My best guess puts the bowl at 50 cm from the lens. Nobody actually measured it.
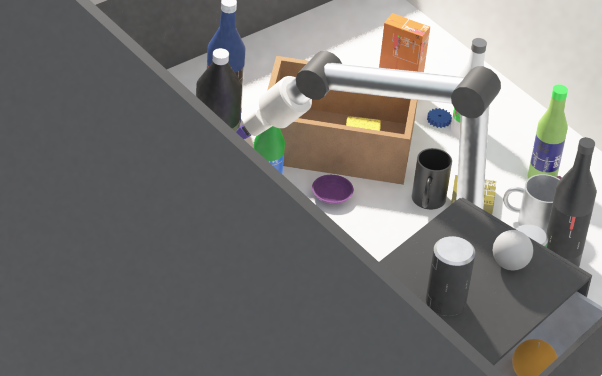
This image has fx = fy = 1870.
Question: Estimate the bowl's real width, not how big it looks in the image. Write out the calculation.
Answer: Distance from the camera ≈ 372.0 cm
Edges: (312, 189), (353, 189)
Apparent span = 353 - 312 = 41 px
Physical span = distance from the camera * apparent span / focal length = 372.0 * 41 / 1870 = 8.2 cm
